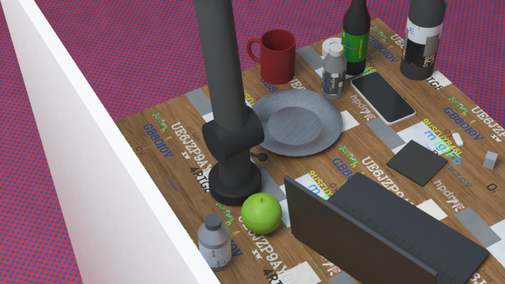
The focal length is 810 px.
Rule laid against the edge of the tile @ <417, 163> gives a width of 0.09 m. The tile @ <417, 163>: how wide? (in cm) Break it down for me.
Physical span = 9.0 cm (from the question)
Answer: 9.0 cm
